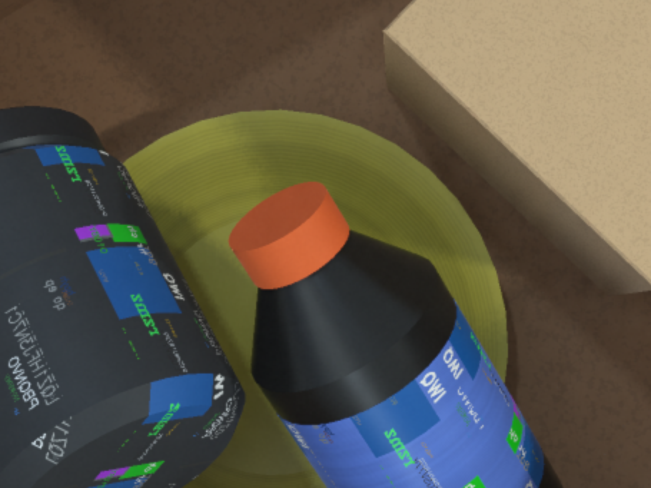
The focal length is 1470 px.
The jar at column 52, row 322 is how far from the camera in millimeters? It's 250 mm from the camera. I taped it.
250
